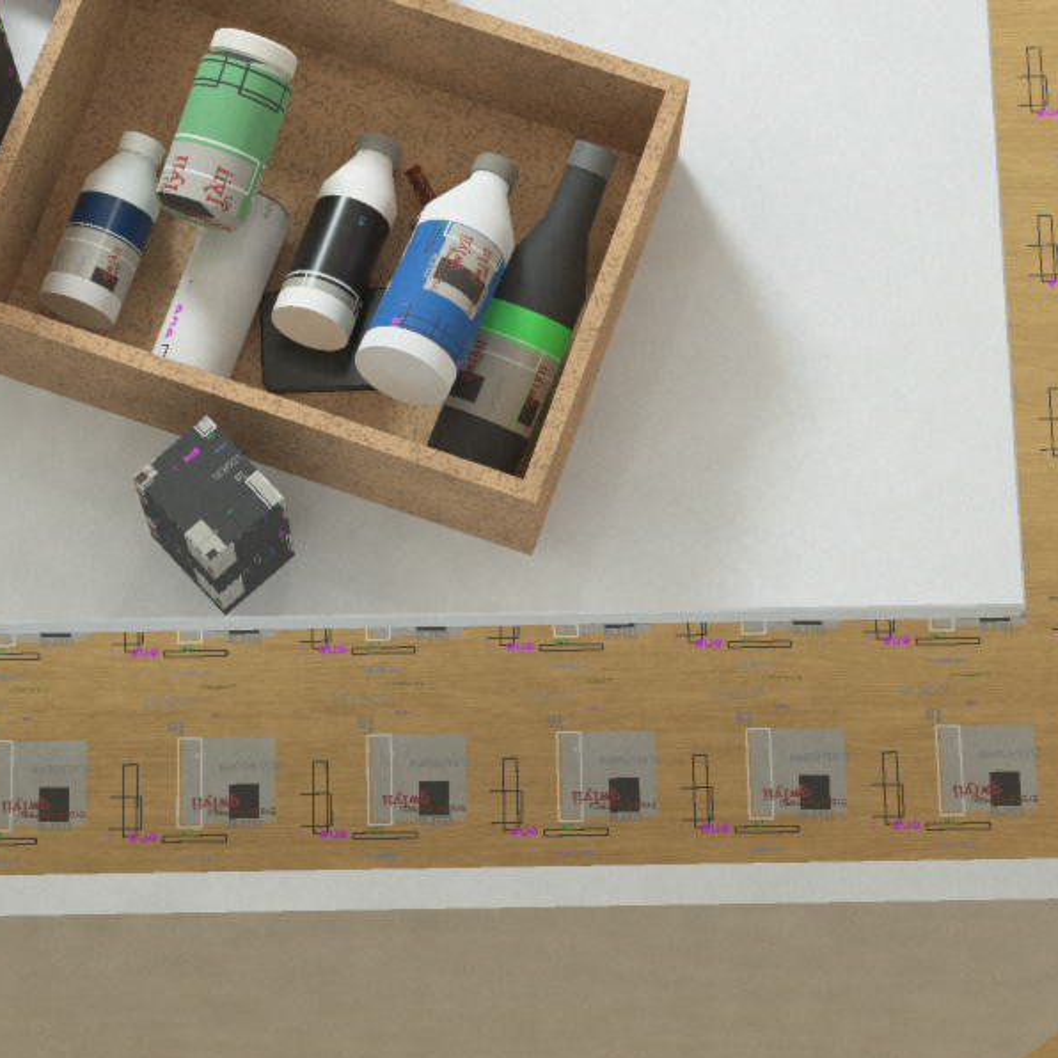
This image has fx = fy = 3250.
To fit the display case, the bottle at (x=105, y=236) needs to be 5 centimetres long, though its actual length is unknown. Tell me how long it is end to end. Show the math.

Depth ≈ 215.1 cm
Edges: (71, 321), (147, 135)
Span in pixels = √((147 - 71)² + (321 - 135)²) = 201 px
Real span = depth · span in pixels / focal length = 215.1 · 201 / 3250 = 13.3 cm
